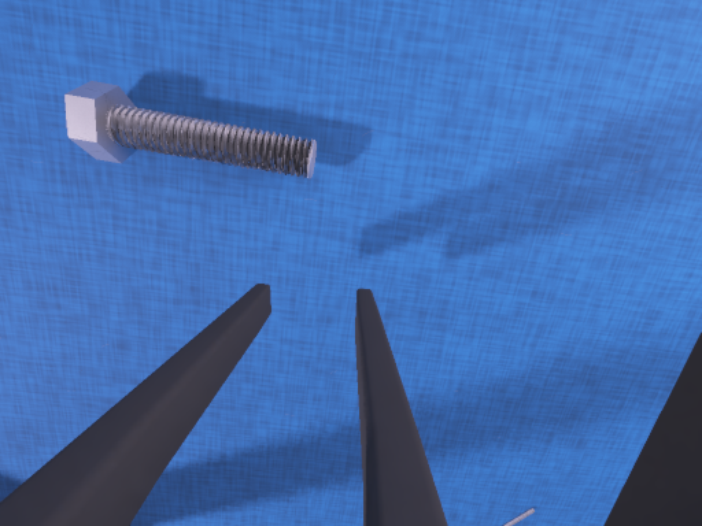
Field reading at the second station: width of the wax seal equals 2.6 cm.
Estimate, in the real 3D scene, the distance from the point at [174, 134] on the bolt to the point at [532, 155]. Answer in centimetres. The 3D distance between the point at [174, 134] on the bolt and the point at [532, 155] comes to 18.5 cm.
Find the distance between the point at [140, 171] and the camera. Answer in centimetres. The camera sees the point at [140, 171] at a depth of 17.7 cm.
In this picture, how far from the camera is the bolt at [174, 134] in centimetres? Along the camera's viewing axis, the bolt at [174, 134] is 14.9 cm out.
